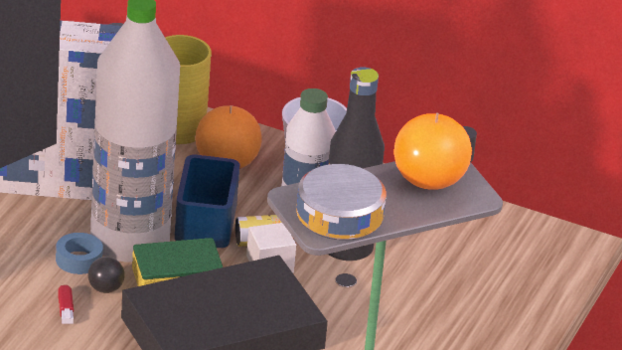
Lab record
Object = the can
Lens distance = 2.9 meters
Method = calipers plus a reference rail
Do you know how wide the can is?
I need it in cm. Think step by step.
Distance from the camera = 290.0 cm (from the question)
Endpoints: (297, 198), (384, 205)
Span in the image = √((384 − 297)² + (205 − 198)²) = 87 px
Focal length ≈ 3020 px
Actual span = distance from the camera × span in the image ÷ focal length = 290.0 × 87 ÷ 3020 = 8.4 cm
